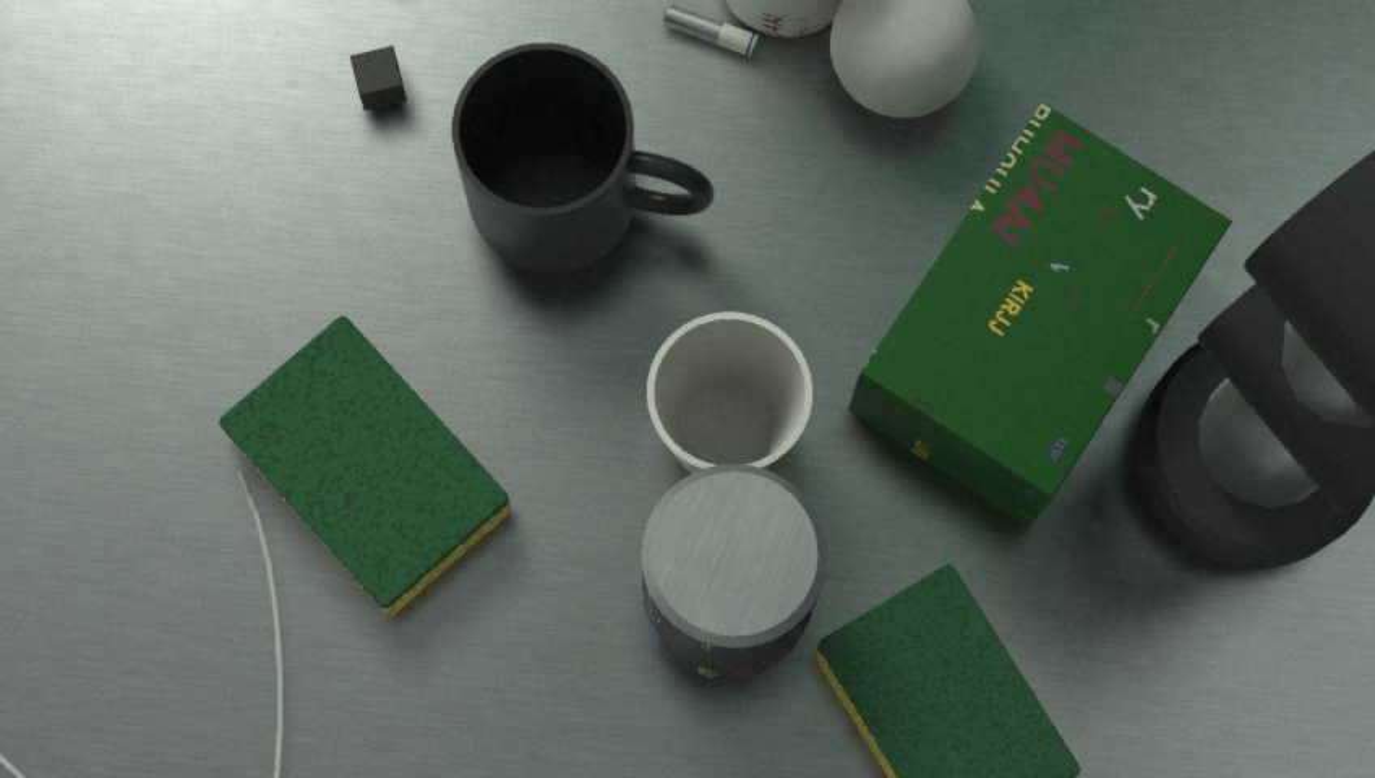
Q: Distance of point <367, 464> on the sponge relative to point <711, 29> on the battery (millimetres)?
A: about 256 millimetres
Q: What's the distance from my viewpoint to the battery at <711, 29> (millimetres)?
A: about 1144 millimetres
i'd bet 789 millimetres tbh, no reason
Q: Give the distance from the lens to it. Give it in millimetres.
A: about 1144 millimetres
